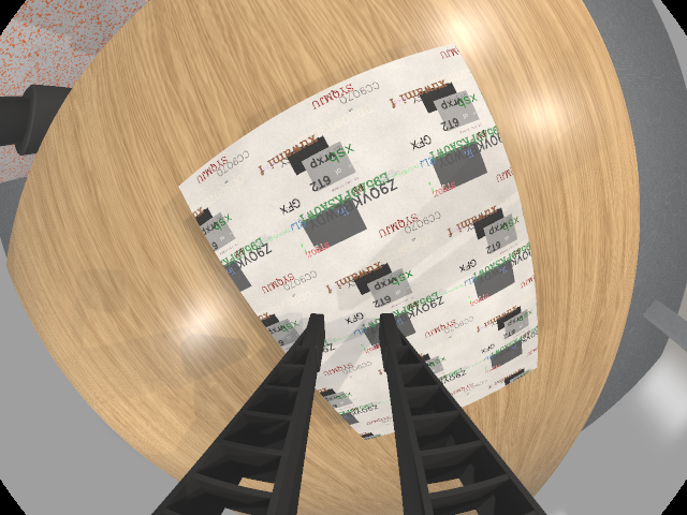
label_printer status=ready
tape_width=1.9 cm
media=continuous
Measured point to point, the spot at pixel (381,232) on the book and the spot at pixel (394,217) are 1 cm apart.
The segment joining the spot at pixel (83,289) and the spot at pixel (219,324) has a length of 19.5 cm.
